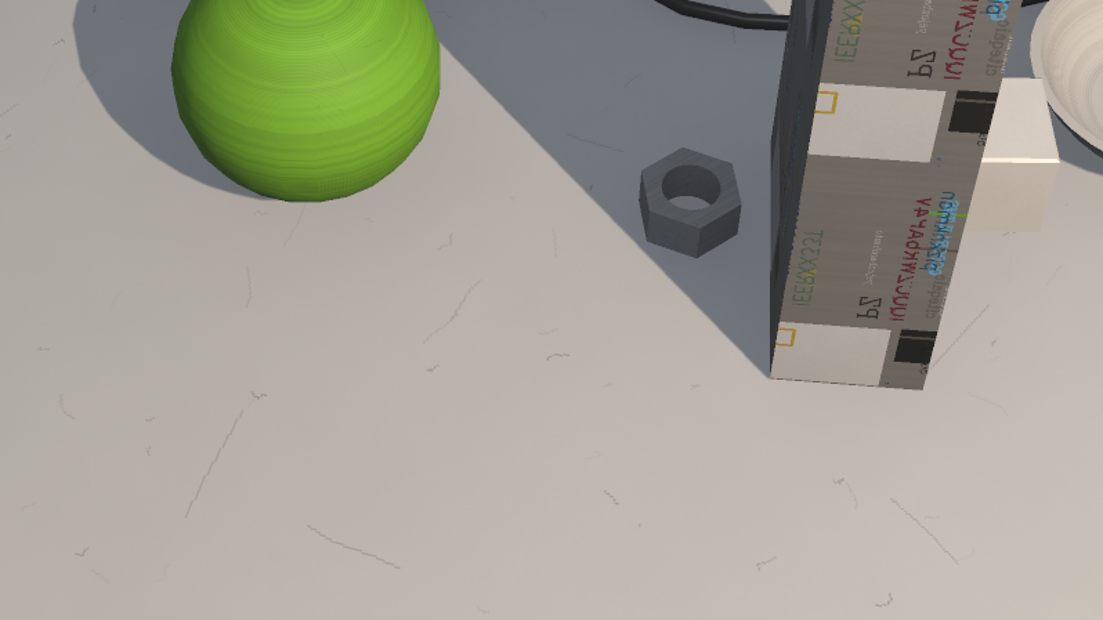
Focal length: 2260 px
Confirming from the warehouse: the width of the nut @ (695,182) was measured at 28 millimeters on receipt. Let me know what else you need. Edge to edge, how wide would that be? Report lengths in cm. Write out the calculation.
Real size ~ 2.8 cm (as stated)
So the width is 2.8 cm.
